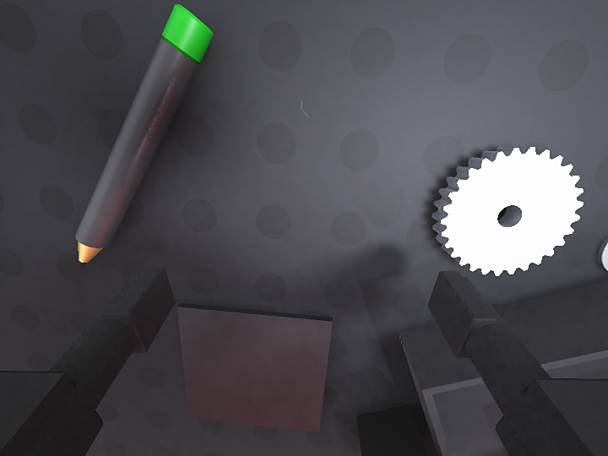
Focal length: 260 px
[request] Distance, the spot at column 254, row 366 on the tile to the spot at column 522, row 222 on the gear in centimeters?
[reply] It's about 15.4 centimeters.
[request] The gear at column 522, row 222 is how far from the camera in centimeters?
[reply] About 10.9 centimeters.
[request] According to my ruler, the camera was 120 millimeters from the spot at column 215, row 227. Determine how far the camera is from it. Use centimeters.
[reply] It's 12 centimeters away.
